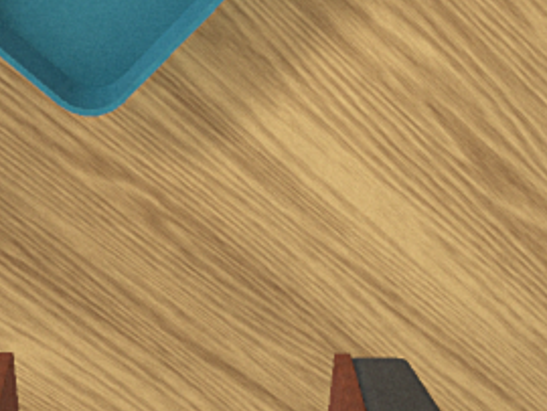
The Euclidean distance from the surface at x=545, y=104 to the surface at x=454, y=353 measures 0.12 meters.
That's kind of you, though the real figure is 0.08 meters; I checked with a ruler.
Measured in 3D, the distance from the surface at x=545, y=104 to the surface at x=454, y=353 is 0.08 meters.
